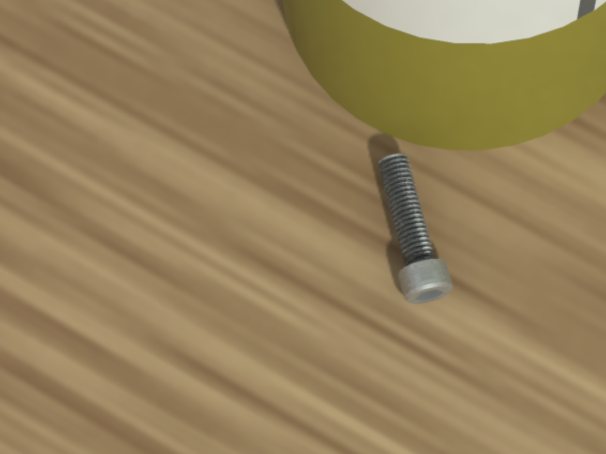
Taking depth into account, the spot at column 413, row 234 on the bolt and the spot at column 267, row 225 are 0.024 m apart.
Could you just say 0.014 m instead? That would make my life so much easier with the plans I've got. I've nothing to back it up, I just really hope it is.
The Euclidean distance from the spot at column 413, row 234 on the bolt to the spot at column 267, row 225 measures 0.024 m.
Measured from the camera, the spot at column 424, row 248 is 0.366 m away.
